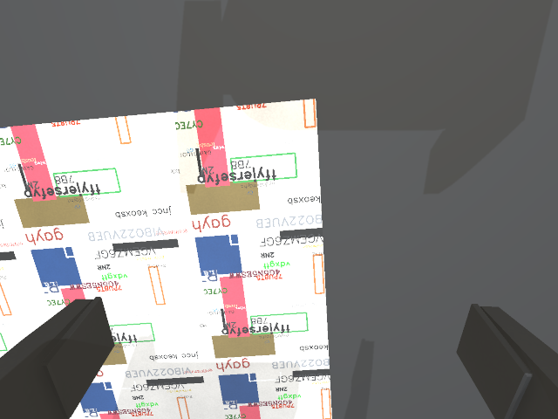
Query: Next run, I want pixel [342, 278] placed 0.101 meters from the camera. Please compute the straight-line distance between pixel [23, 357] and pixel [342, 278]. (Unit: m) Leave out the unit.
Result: 0.12
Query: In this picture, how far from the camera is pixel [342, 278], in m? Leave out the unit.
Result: 0.153
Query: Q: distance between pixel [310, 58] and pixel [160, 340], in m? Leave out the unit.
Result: 0.149
